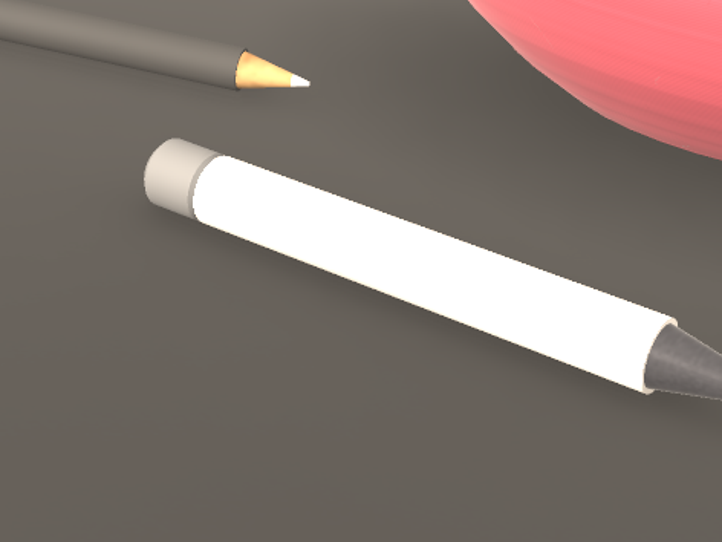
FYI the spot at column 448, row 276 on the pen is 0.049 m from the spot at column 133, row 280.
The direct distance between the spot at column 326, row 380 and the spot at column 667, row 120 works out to 0.146 m.
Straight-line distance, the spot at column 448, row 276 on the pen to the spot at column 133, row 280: 0.049 m.
